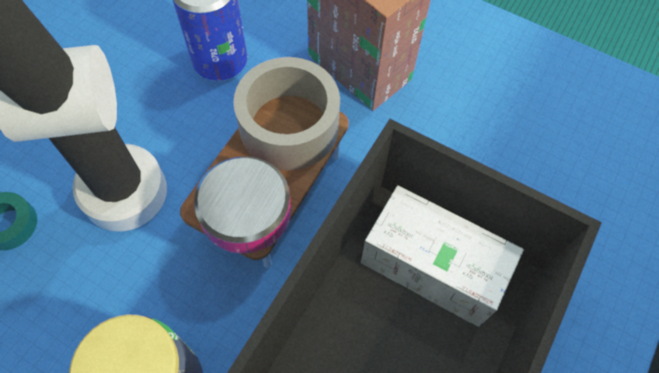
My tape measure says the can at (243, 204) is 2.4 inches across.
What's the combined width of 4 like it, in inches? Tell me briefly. It works out to 9.6 inches.
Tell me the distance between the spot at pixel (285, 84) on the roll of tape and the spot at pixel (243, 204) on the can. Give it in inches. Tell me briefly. I get 4.2 inches.
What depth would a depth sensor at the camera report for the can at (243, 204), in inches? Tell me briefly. It's 14.9 inches away.
